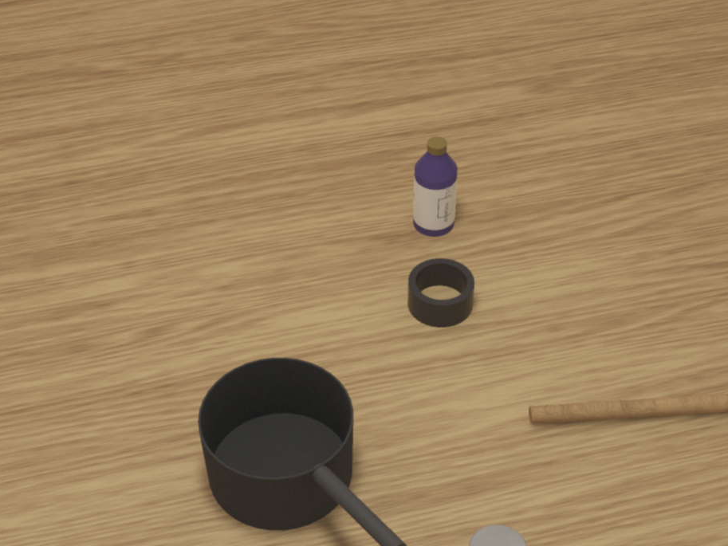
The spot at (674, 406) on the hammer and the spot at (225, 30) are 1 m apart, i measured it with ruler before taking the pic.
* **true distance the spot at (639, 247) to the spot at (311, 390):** 0.5 m
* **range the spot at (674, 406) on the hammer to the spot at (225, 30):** 1 m
